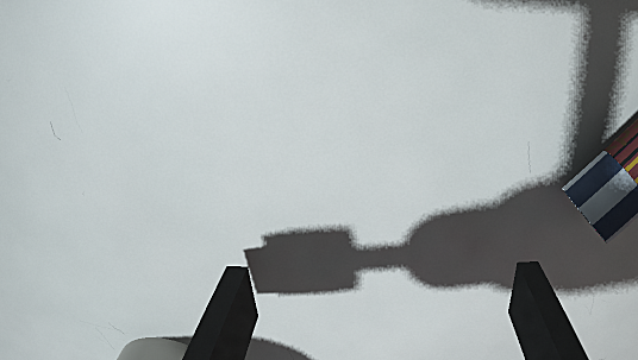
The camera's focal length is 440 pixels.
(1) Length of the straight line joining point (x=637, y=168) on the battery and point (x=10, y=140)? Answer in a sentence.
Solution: It's about 21.8 centimeters.
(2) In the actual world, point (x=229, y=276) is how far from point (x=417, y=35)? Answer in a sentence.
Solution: I get 9.7 centimeters.
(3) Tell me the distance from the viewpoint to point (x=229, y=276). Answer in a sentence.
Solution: It's 14.4 centimeters away.
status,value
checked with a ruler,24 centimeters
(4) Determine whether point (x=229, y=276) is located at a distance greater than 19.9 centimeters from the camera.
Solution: yes
